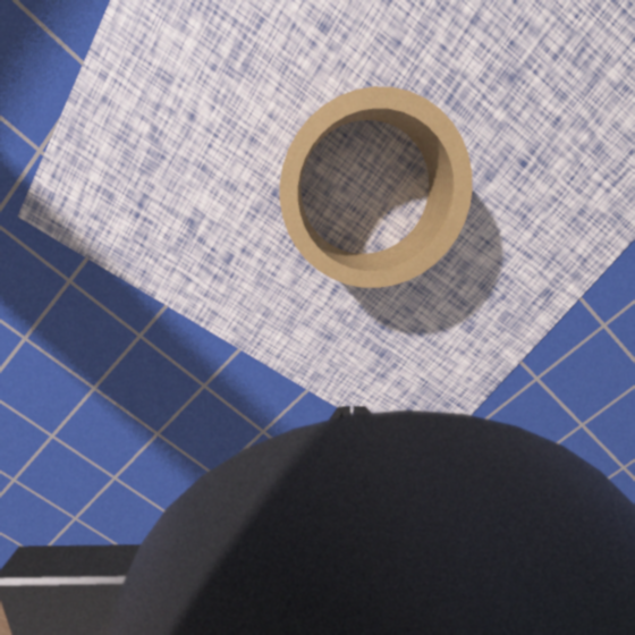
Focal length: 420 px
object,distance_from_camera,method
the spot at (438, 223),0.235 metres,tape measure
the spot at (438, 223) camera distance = 0.235 metres
